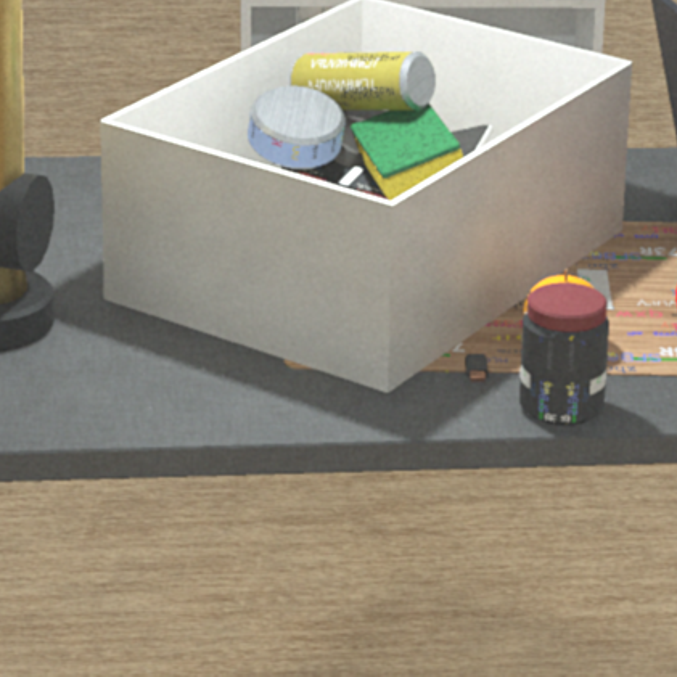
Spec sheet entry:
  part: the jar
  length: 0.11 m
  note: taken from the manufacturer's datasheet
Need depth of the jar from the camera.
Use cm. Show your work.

Actual span = 11.0 cm, as given
Edge pixels: (560, 425), (568, 284)
Span in pixels = sqrt((568 - 560)^2 + (425 - 284)^2) = 141 px
Focal length: about 2710 px
Depth = focal length * actual span / span in pixels = 2710 * 11.0 / 141 = 211.4 cm
